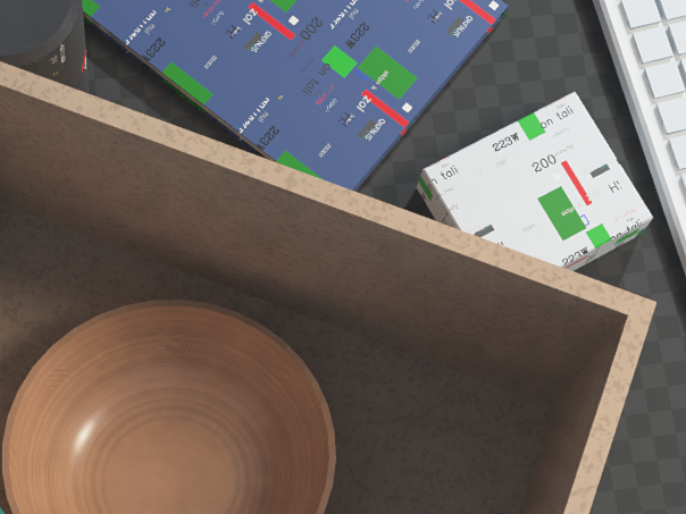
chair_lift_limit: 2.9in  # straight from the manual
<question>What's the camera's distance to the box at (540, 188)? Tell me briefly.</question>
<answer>Approximately 40.1in.</answer>
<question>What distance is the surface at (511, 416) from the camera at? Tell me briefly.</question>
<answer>I'd estimate 39.8in.</answer>
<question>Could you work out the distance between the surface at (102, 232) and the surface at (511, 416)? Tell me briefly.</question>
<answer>roughly 8.2in</answer>
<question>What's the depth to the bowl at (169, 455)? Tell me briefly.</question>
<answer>Depth: 38.8in.</answer>
